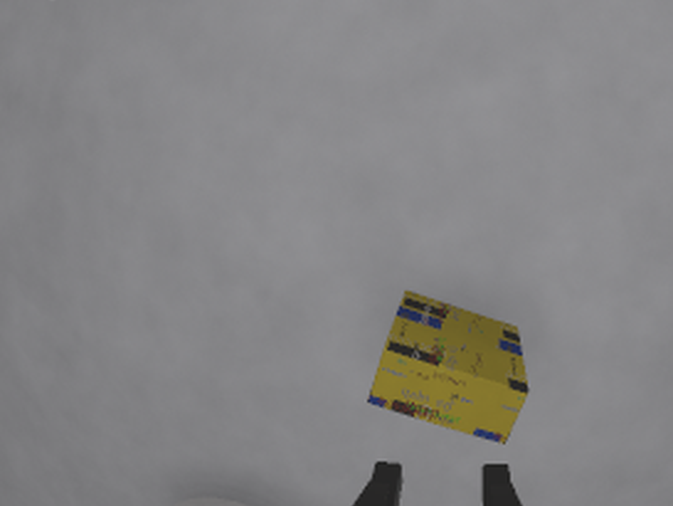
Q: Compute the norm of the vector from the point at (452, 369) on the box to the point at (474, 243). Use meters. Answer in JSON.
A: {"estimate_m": 0.099}
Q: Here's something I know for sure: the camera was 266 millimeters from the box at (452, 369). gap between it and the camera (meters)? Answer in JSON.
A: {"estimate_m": 0.266}
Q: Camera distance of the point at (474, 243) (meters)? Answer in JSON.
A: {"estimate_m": 0.334}
